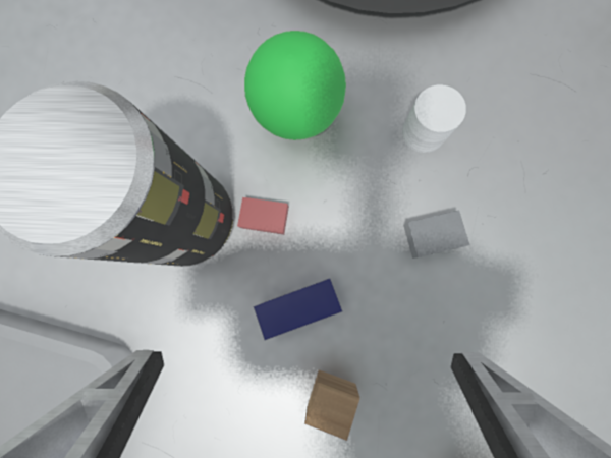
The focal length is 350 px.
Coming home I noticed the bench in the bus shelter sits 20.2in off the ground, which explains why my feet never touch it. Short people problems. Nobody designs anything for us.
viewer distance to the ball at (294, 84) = 7.4in
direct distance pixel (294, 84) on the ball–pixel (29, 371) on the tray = 9.9in
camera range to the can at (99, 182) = 4.7in
